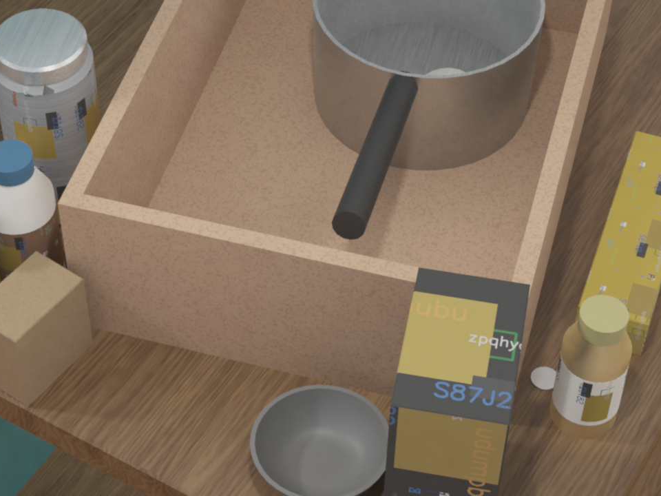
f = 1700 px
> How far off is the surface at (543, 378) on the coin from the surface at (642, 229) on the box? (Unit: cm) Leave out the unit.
13.3
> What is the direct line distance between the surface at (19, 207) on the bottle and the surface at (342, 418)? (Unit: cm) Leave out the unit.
25.1
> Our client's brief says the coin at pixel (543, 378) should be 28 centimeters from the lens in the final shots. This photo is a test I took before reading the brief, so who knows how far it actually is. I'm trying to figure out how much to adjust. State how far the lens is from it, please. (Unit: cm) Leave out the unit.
113.2
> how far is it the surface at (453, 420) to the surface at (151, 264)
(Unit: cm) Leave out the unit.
26.2
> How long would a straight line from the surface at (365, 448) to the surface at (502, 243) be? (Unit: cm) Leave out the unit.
20.8
